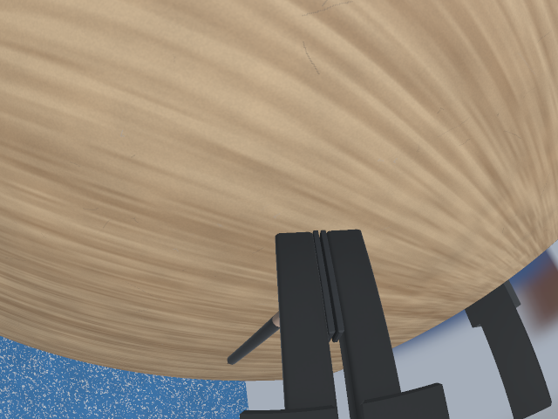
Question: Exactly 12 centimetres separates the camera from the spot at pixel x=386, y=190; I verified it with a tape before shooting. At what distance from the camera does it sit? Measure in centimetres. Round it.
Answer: 12 centimetres

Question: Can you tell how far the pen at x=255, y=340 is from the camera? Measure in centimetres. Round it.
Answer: ~22 centimetres

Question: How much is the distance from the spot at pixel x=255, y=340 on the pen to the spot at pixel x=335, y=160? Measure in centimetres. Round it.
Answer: ~18 centimetres

